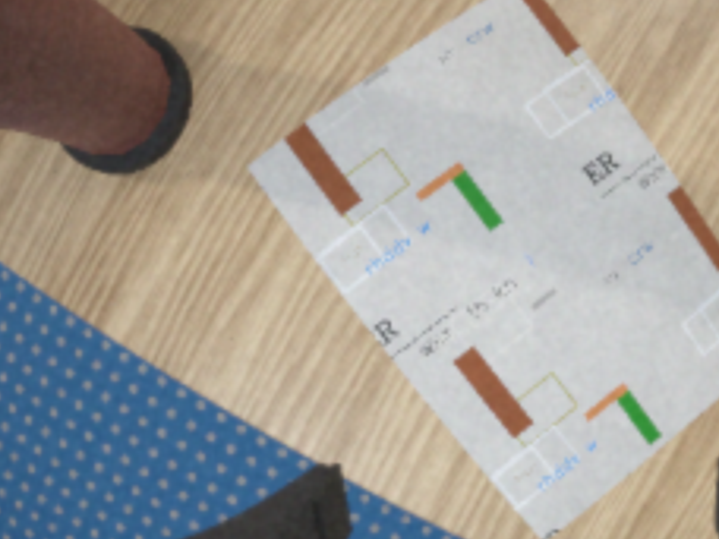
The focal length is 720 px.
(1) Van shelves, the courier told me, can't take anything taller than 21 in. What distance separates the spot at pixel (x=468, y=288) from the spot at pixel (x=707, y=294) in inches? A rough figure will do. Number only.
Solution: 6
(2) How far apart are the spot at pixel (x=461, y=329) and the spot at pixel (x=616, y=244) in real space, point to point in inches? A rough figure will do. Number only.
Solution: 4
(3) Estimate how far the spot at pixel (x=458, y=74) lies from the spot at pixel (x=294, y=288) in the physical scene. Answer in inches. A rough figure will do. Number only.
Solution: 6
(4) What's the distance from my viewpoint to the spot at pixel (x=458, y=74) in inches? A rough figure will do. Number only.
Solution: 17
